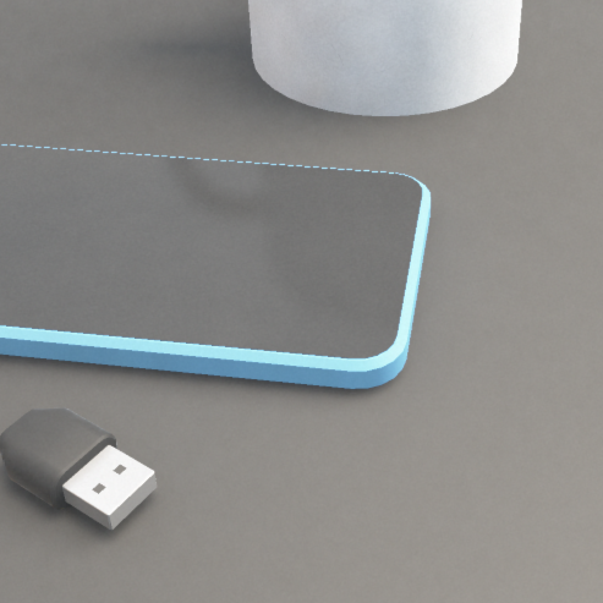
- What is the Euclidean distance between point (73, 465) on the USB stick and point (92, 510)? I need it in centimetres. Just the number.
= 0.9
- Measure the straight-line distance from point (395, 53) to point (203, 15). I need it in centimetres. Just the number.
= 10.2
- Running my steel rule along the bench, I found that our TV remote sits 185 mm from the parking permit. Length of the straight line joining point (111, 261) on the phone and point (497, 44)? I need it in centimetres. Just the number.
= 13.9
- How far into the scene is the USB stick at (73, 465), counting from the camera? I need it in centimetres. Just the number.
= 19.9
